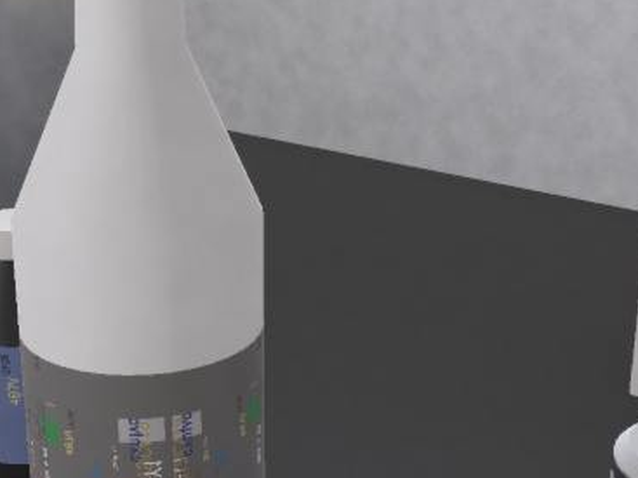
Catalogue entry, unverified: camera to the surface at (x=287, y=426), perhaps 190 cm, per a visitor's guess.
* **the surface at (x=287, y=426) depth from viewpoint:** 219 cm
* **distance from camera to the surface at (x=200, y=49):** 376 cm
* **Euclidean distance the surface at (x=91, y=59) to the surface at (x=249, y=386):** 11 cm
